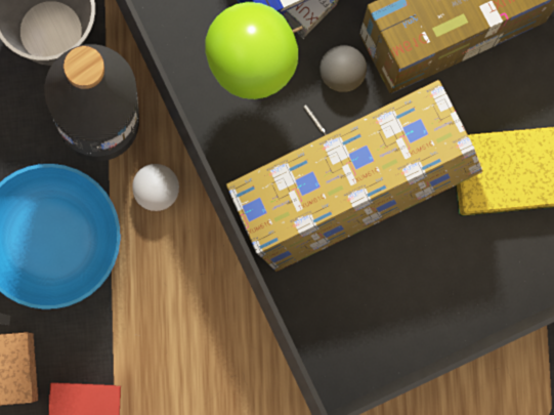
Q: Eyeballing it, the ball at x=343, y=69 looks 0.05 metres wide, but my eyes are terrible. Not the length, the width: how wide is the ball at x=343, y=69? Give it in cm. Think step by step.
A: Distance ≈ 152.8 cm
Endpoints: (327, 84), (359, 52)
Span in pixels = √((359 − 327)² + (84 − 52)²) = 45 px
Focal length ≈ 1670 px
True span = distance × span in pixels ÷ focal length = 152.8 × 45 ÷ 1670 = 4.1 cm
